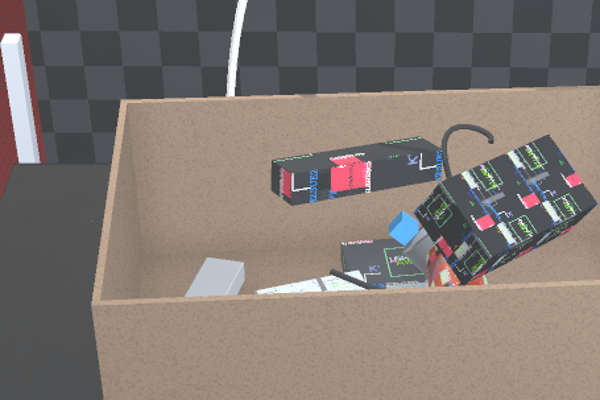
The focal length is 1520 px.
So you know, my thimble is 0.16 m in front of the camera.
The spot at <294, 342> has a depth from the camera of 1.51 m.
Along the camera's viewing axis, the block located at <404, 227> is 1.81 m out.
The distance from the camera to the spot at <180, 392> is 1.54 m.
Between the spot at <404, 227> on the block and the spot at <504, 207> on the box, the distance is 0.23 m.
